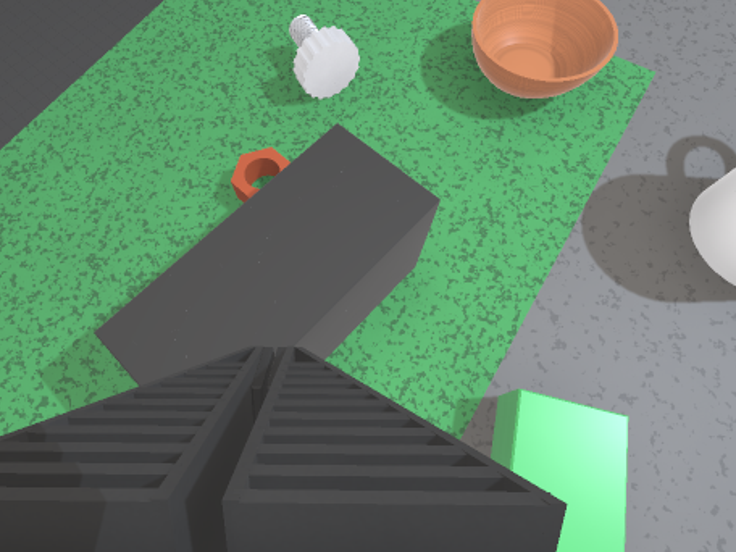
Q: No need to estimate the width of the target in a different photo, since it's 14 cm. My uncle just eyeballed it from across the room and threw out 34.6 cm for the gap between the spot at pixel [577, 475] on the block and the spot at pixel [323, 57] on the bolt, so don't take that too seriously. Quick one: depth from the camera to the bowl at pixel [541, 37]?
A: Around 36.8 cm.
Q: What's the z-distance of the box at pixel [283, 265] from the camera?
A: Around 20 cm.
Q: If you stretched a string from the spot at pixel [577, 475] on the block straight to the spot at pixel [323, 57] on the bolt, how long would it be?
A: Around 29.9 cm.
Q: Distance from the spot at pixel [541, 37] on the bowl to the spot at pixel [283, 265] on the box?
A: Around 30.6 cm.
